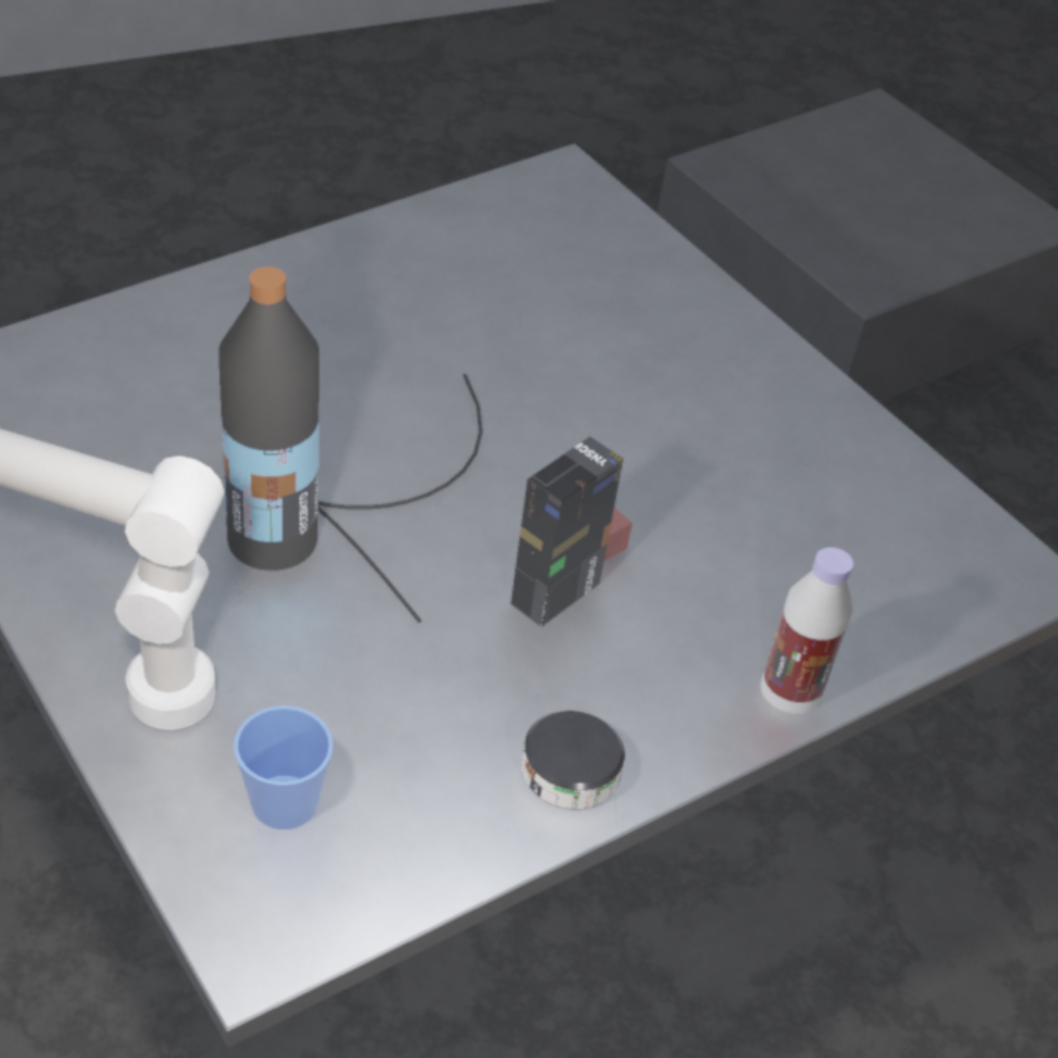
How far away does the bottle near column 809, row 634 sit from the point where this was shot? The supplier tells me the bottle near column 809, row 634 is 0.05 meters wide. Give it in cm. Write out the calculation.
Actual size = 5.0 cm (your figure)
Opposite edges: (781, 620), (841, 640)
Size in pixels = sqrt((841 - 781)**2 + (640 - 620)**2) = 63 px
Focal length ~ 1680 px
Depth = focal length * actual size / size in pixels = 1680 * 5.0 / 63 = 133.3 cm
